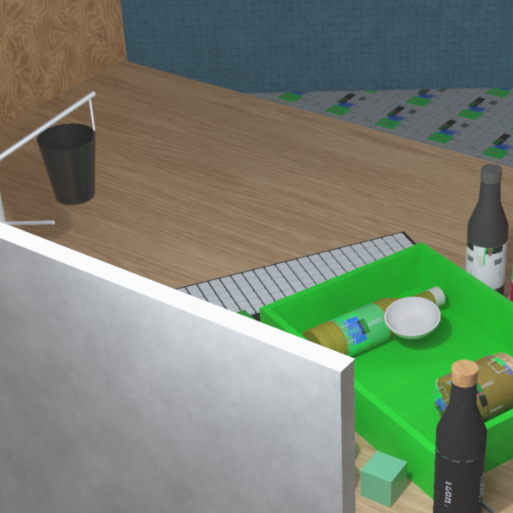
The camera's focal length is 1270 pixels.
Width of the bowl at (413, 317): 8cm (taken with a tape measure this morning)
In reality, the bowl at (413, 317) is 8cm wide.
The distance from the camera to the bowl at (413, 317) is 188cm.
